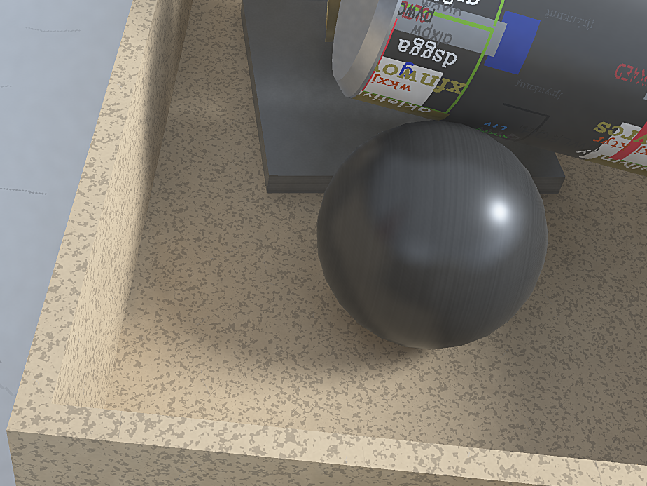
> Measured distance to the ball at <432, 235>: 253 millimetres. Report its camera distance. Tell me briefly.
253 millimetres.
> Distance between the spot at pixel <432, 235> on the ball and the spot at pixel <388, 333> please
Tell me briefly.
It comes to 35 millimetres.
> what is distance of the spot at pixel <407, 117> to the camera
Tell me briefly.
The depth is 362 millimetres.
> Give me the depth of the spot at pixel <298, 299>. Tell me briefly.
The camera is 306 millimetres from the spot at pixel <298, 299>.
